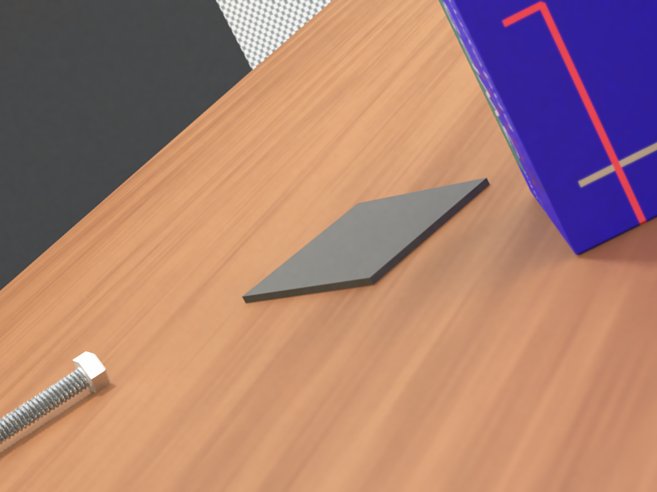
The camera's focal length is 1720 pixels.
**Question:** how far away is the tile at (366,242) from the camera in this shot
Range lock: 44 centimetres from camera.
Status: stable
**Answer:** 44 centimetres.

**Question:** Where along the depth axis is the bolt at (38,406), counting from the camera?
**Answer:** 43.3 centimetres.

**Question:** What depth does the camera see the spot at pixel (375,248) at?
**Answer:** 43.1 centimetres.

